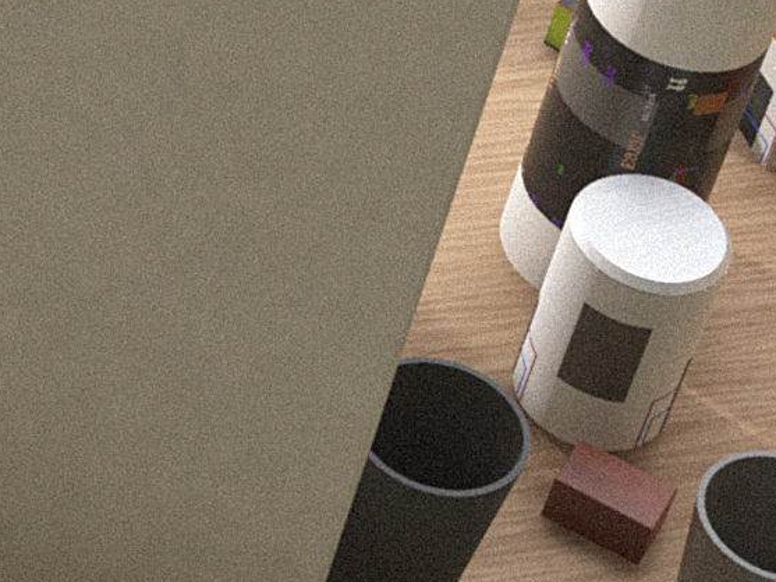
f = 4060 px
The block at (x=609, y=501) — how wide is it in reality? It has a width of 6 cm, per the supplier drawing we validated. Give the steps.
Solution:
Actual size = 6.0 cm (your figure)
So the width is 6.0 cm.
